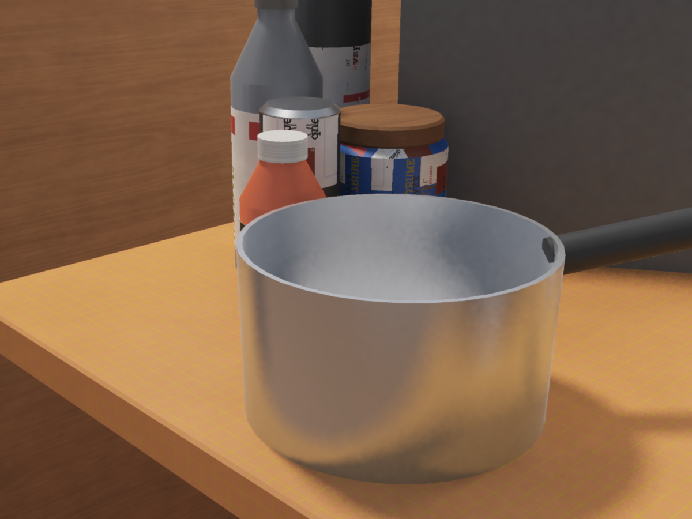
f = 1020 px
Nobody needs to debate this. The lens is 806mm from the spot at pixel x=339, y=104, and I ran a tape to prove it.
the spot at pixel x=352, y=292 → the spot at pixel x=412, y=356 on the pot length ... 166mm
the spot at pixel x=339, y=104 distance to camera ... 806mm
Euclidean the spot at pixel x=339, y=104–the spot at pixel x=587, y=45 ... 197mm
